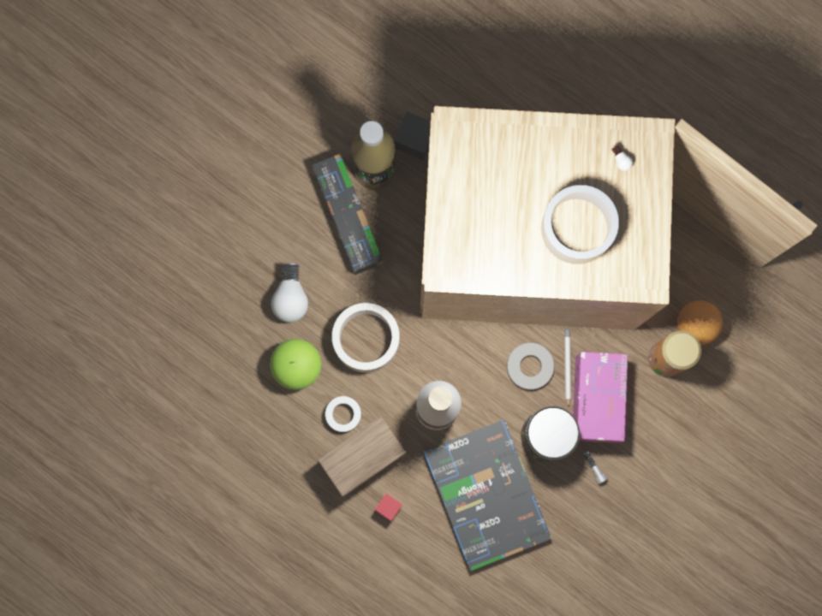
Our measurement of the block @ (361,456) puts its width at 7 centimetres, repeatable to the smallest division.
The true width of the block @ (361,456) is 7 centimetres.
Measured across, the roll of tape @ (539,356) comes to 7 centimetres.
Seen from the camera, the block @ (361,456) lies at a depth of 243 centimetres.
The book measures 14 centimetres across.
